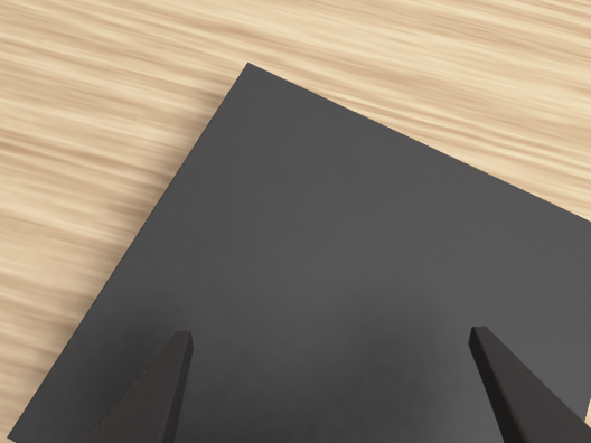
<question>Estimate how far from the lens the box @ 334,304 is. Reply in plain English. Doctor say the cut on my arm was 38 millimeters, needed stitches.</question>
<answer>That's 204 millimeters.</answer>
